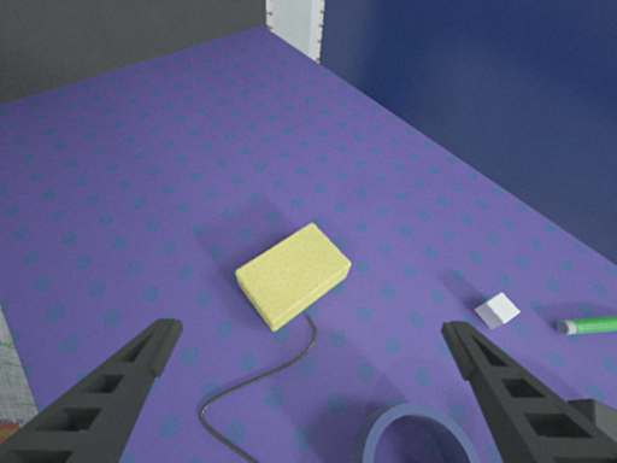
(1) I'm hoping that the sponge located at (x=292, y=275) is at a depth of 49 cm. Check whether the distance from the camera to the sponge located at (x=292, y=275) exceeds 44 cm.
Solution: no
